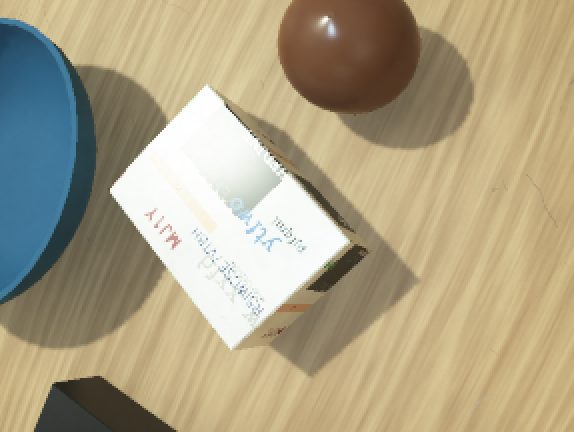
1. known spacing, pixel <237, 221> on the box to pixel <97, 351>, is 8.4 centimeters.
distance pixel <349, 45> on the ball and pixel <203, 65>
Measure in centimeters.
7.4 centimeters.
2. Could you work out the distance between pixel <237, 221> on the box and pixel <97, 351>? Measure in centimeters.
8.4 centimeters.
